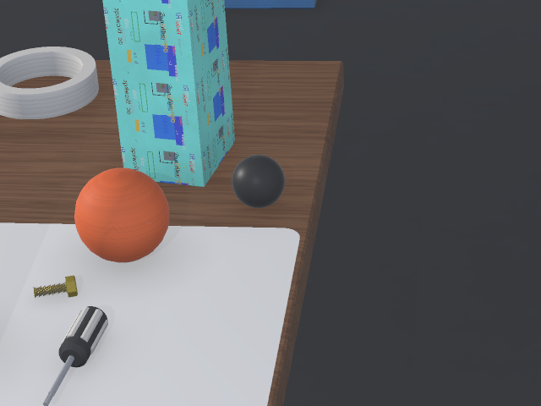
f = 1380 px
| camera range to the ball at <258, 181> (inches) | 39.8 |
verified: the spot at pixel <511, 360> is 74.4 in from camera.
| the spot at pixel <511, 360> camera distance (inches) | 74.4 |
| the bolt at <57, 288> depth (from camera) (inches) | 37.1 |
